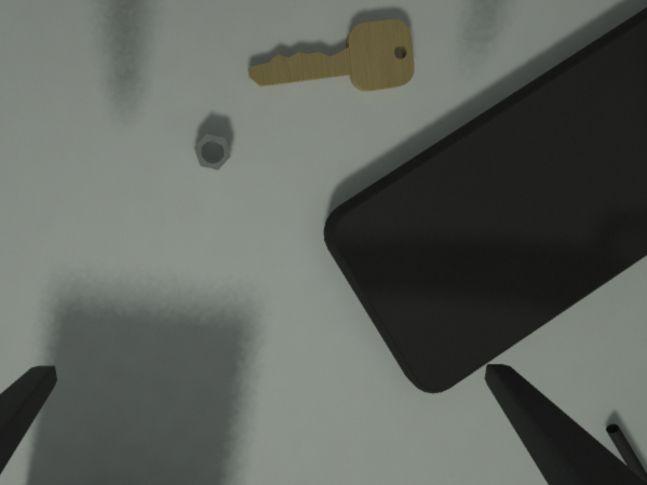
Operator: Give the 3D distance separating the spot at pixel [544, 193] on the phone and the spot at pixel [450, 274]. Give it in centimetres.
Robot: 4
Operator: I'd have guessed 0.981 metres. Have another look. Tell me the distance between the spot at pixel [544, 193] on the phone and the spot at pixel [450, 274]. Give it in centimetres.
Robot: 4
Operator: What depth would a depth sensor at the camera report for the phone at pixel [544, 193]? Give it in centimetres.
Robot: 17.9
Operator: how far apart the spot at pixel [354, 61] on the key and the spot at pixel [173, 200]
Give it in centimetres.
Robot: 7
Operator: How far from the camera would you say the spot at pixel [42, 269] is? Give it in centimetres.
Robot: 15.5
